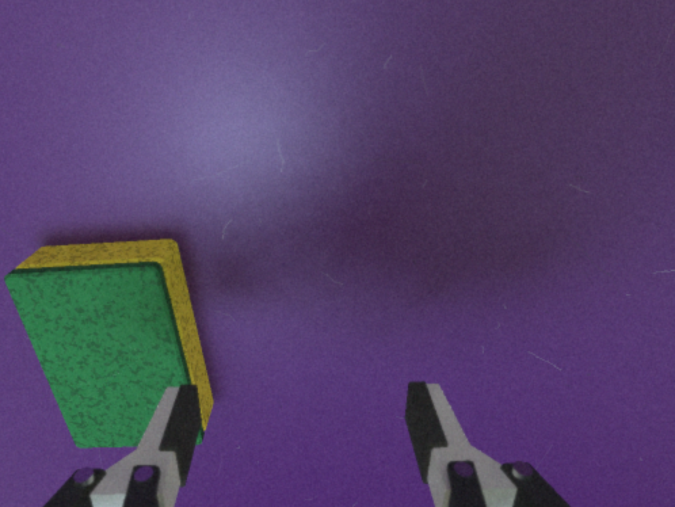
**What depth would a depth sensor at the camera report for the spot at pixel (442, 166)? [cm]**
17.2 cm

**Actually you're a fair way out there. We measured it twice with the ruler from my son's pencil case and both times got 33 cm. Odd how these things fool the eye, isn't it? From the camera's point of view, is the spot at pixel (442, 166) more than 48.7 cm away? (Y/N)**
N

